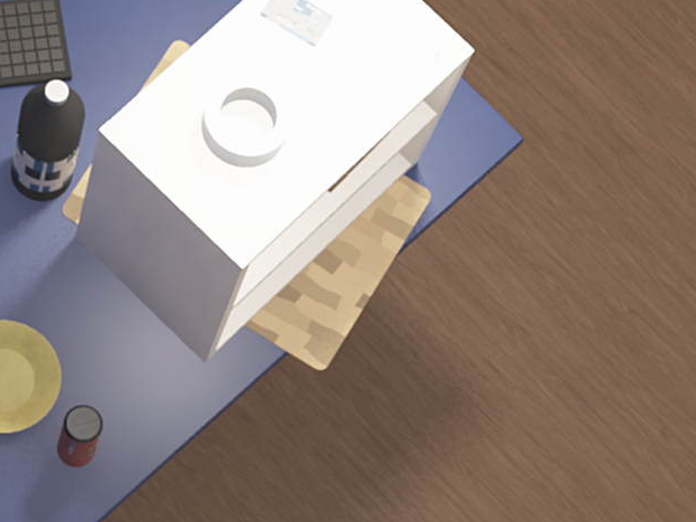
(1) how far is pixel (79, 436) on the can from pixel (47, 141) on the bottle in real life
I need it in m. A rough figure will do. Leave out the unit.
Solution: 0.4
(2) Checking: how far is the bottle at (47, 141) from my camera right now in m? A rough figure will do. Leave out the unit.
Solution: 4.1
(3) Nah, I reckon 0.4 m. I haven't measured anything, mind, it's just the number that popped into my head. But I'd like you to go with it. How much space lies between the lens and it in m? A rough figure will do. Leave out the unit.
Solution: 4.1
